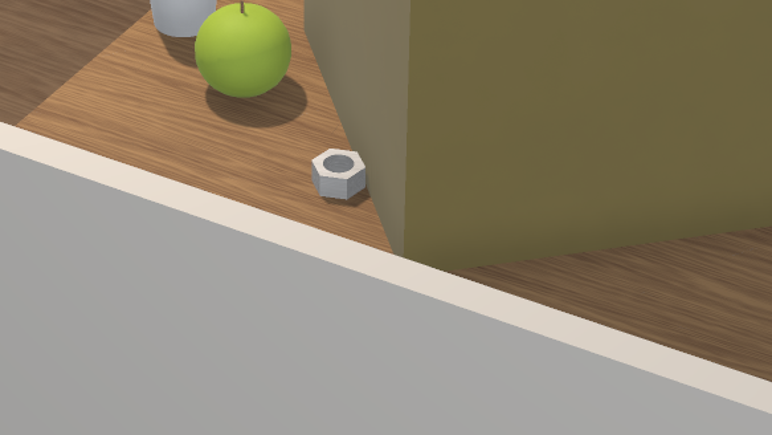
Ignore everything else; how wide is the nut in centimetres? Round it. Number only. 4
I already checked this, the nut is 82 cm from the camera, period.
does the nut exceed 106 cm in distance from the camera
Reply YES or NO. NO
